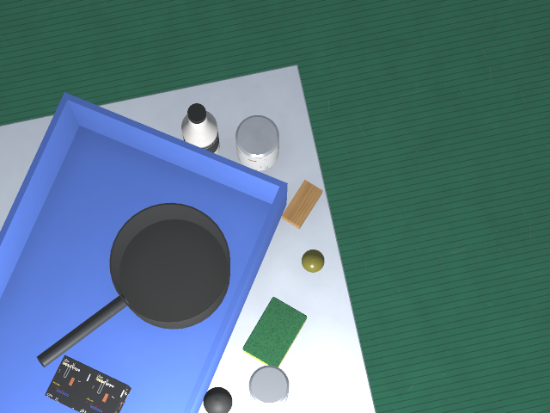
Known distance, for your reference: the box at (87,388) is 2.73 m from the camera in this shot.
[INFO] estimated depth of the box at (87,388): 2.73 m
